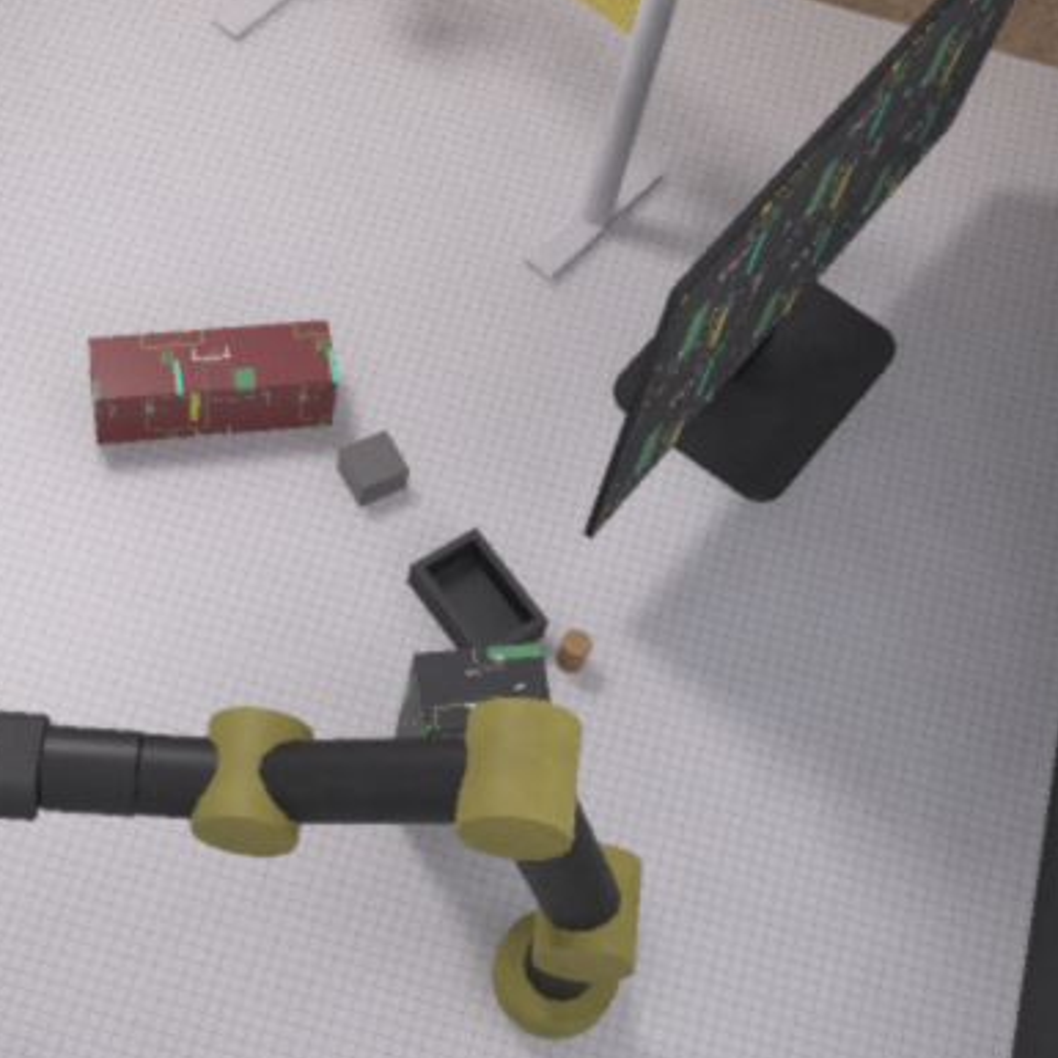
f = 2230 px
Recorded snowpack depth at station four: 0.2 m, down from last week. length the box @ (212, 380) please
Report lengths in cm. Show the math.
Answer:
Depth ~ 176.5 cm
Endpoints: (91, 391), (335, 371)
Size in pixels = sqrt((335 - 91)**2 + (391 - 371)**2) = 245 px
True size = depth * size in pixels / focal length = 176.5 * 245 / 2230 = 19.4 cm
